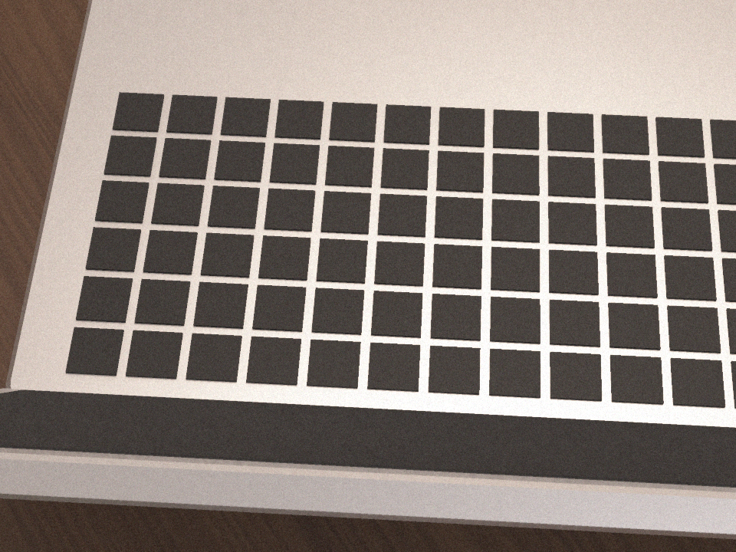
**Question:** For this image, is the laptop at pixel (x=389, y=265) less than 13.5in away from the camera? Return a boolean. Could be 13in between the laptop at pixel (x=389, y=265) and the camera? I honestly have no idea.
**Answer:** False

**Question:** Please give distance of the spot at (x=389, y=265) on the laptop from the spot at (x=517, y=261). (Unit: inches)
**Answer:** 1.7

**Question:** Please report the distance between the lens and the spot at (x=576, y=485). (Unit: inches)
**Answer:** 9.2

